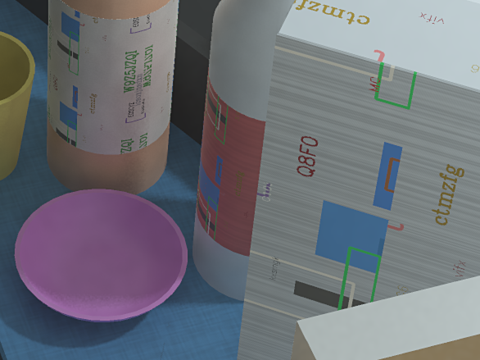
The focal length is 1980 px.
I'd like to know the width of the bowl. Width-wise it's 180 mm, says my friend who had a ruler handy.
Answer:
Using the given value, 180 mm.
